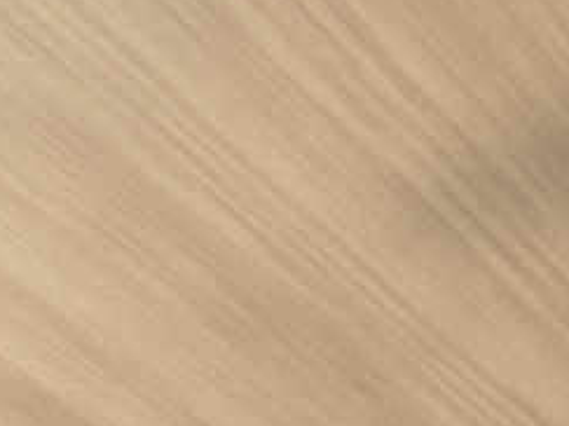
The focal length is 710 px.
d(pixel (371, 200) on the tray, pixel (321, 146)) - 1.4 centimeters.
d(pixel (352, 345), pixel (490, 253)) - 3.3 centimeters.
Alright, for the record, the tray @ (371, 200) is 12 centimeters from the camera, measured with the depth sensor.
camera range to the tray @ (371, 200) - 12 centimeters.
